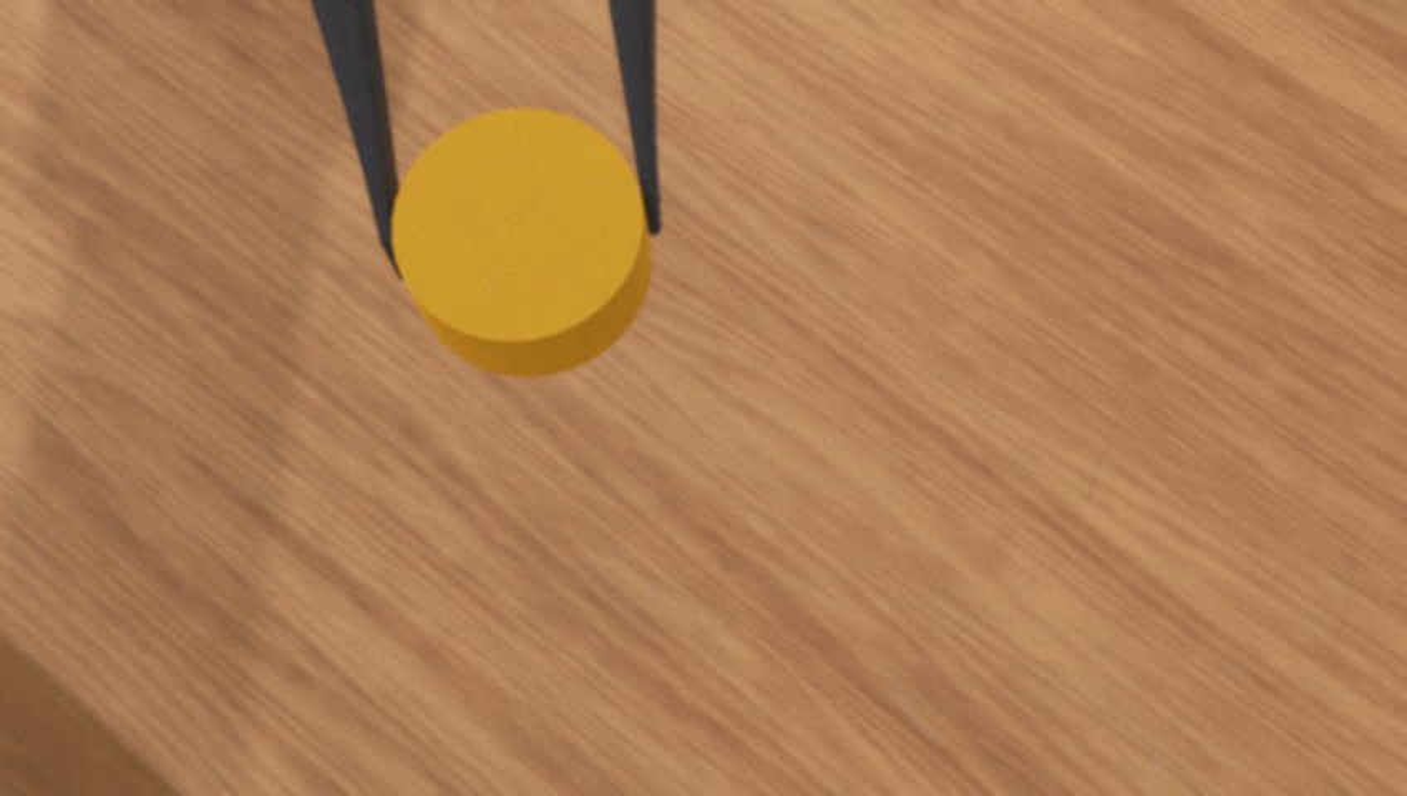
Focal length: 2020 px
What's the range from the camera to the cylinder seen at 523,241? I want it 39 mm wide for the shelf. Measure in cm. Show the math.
True span ≈ 4.5 cm
Edges: (409, 288), (640, 196)
Apparent span = √((640 − 409)² + (288 − 196)²) = 249 px
Distance = focal length × true span / apparent span = 2020 × 4.5 / 249 = 36.5 cm
